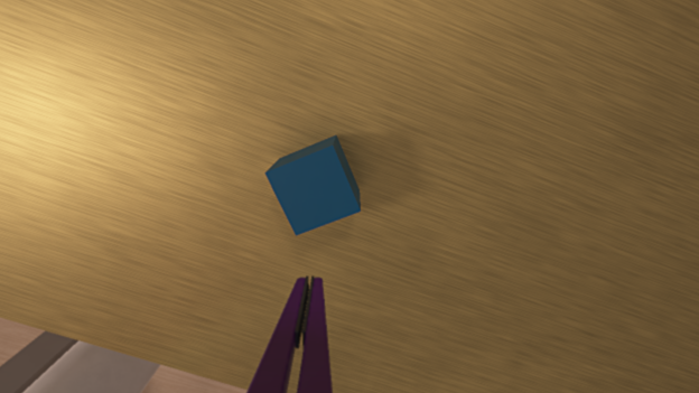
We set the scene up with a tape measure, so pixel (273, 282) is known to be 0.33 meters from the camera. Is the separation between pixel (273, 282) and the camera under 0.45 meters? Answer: yes
